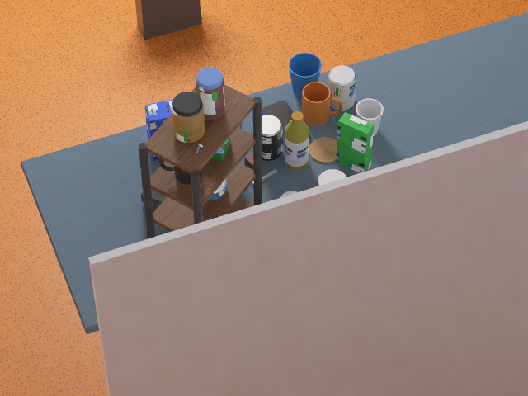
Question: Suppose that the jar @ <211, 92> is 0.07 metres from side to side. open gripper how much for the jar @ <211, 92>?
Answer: 0.07 metres

